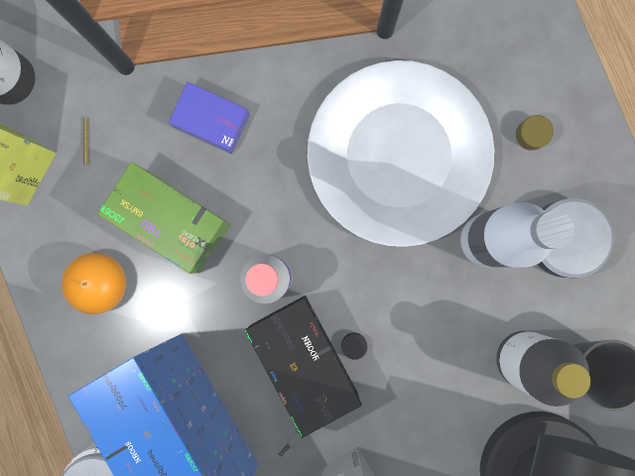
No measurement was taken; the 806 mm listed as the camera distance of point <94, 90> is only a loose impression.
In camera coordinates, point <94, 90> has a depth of 813 mm.
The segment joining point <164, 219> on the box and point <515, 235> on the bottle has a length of 345 mm.
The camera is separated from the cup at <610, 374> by 786 mm.
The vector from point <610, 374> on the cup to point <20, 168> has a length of 658 mm.
